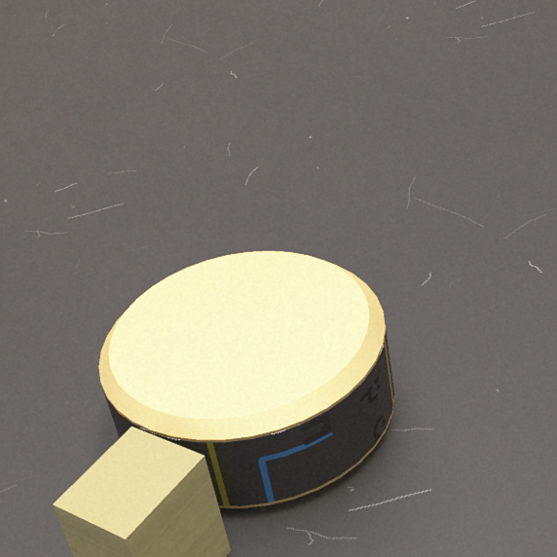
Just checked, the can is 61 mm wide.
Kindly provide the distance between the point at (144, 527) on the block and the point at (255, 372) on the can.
Approximately 46 mm
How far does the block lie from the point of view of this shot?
Approximately 231 mm
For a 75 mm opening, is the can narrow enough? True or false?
True
